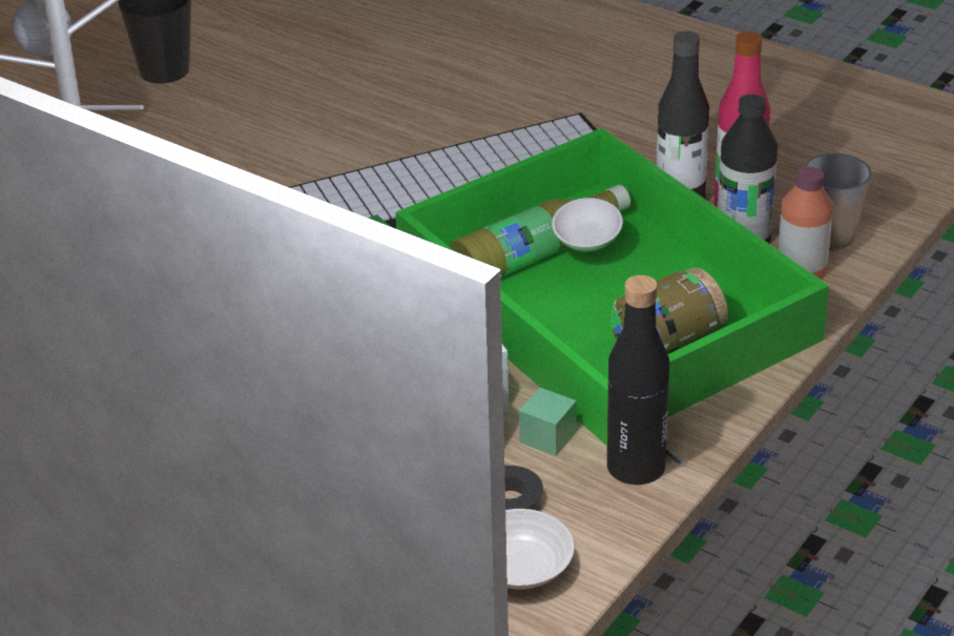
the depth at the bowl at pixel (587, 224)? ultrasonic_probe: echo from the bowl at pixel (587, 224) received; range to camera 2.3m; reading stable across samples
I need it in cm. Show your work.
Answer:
Depth ≈ 230.0 cm (your figure)
There's nothing to calculate: the depth is 230.0 cm.
